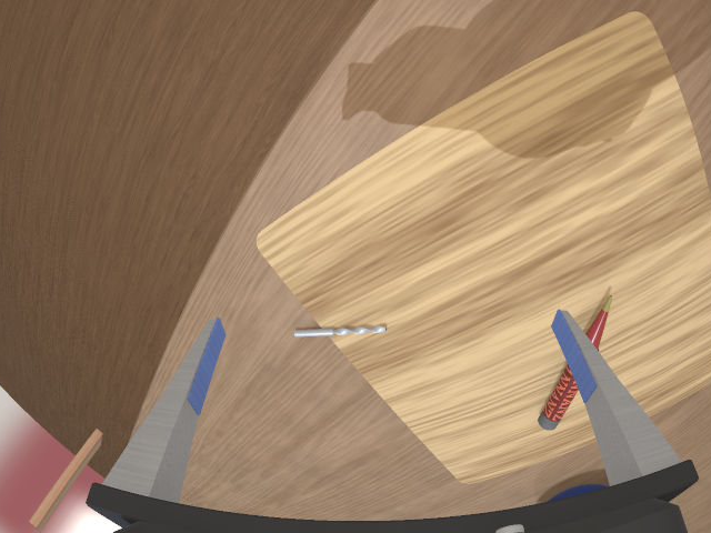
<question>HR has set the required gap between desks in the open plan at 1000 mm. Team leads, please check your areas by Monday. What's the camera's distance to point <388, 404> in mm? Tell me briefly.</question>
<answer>The distance from the camera to point <388, 404> is 309 mm.</answer>
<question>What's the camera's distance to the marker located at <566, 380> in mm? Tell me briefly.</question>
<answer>The distance from the camera to the marker located at <566, 380> is 249 mm.</answer>
